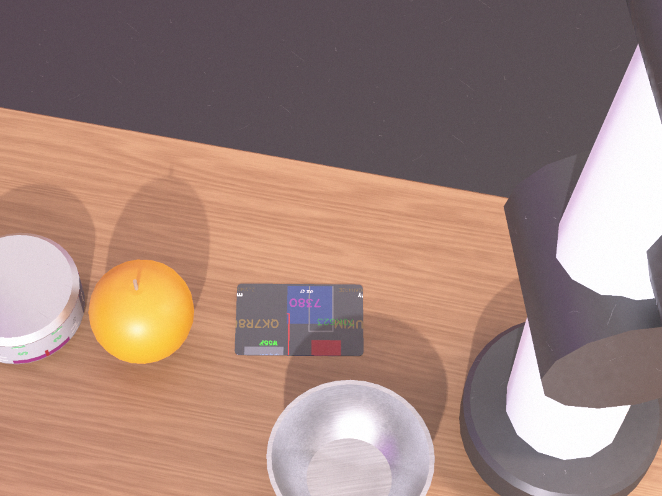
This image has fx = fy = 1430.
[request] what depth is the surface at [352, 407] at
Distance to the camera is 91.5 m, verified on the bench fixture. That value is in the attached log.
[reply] I think there's been a mix-up: it looks like 91.5 cm, not 91.5 m.
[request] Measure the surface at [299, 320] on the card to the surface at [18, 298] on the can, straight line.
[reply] 18.7 cm
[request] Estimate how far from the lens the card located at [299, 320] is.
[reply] 96.7 cm
